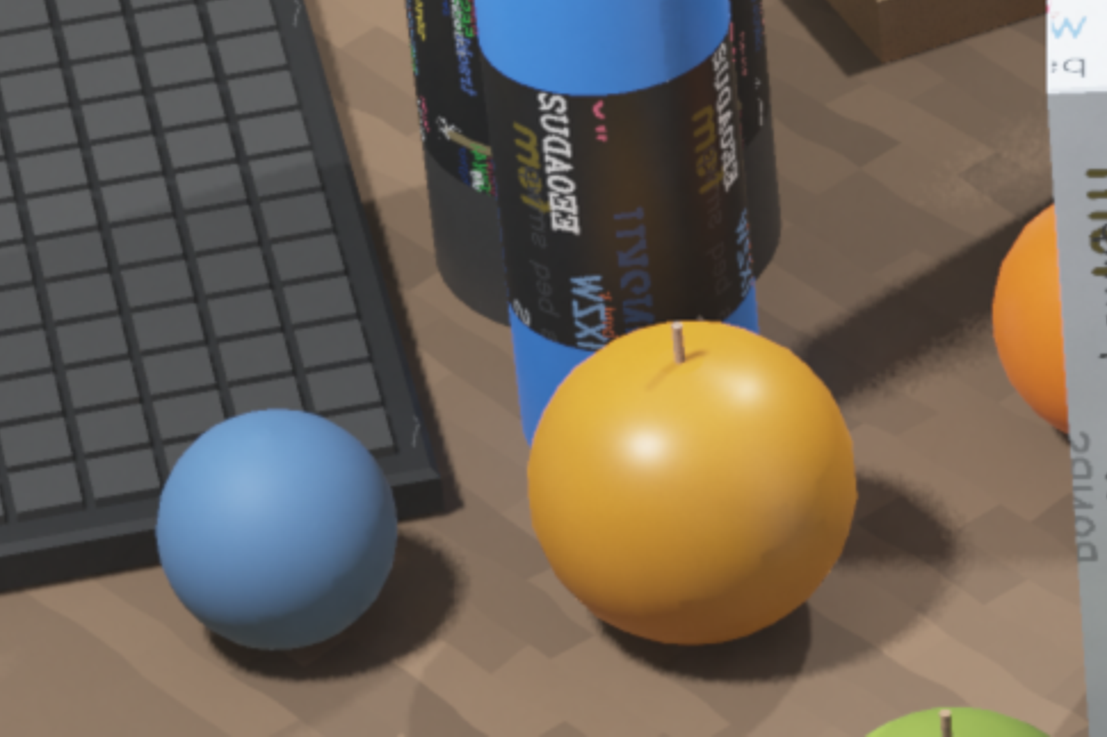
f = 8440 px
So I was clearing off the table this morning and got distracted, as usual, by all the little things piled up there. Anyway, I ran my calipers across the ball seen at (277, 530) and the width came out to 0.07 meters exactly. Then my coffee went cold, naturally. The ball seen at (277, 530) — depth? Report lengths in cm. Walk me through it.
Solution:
Actual size = 7.0 cm (as stated)
Edges: (172, 477), (383, 582)
Size in the image = sqrt((383 - 172)**2 + (582 - 477)**2) = 236 px
Distance from the camera = focal length * actual size / size in the image = 8440 * 7.0 / 236 = 250.3 cm
